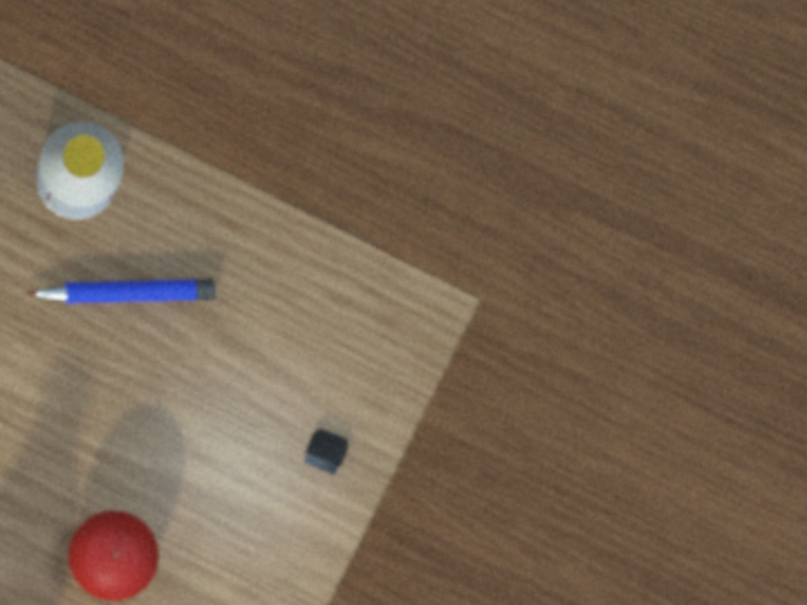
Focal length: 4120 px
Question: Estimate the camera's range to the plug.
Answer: That's 3.1 metres.

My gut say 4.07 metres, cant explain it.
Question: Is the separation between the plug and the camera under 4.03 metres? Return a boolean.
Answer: true

